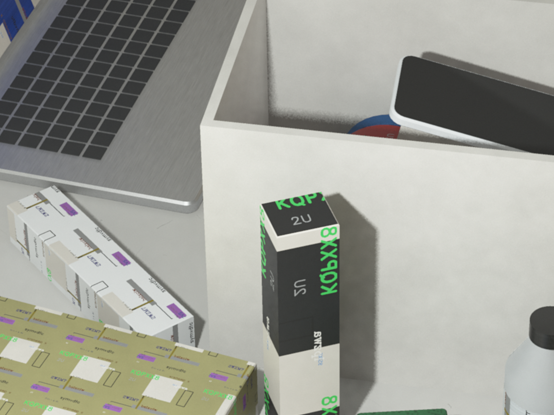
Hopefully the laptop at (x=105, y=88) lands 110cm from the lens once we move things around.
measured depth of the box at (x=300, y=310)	168cm.
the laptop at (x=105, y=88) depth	209cm.
